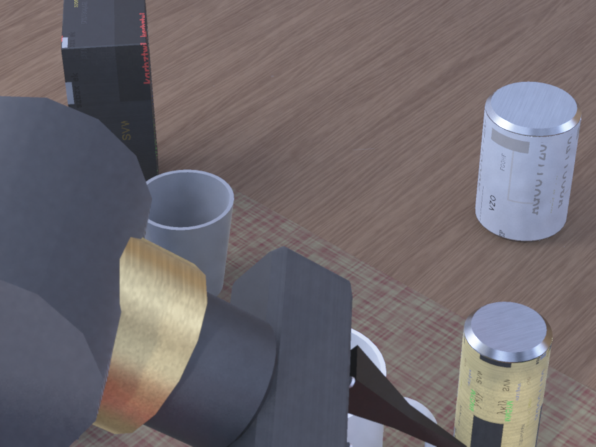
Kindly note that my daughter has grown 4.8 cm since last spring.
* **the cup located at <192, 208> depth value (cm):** 105.7
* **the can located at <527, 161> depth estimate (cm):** 105.4
